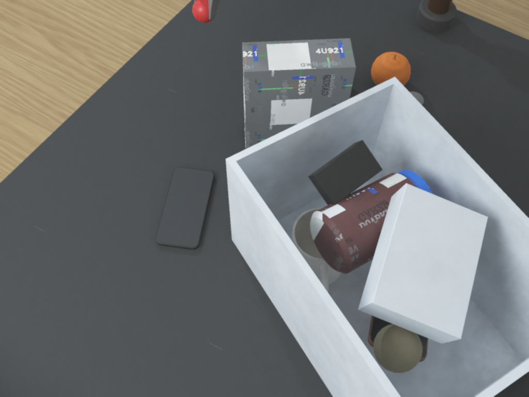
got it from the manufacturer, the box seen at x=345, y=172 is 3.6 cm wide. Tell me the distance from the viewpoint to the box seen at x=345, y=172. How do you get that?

True size = 3.6 cm, as given
Edge pixels: (334, 157), (356, 188)
Size in the image = sqrt((356 - 334)^2 + (188 - 157)^2) = 38 px
Focal length: about 580 px
Distance from the camera = focal length * true size / size in the image = 580 * 3.6 / 38 = 54.9 cm
